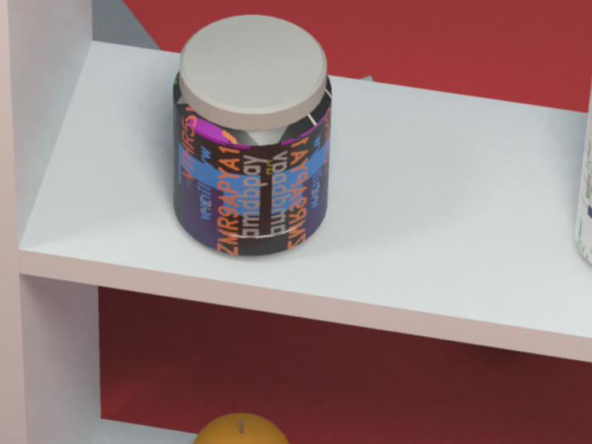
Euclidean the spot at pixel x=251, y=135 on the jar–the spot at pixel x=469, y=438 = 46 centimetres
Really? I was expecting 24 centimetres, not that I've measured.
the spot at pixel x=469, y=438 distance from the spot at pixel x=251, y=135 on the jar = 46 centimetres
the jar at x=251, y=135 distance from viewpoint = 173 centimetres
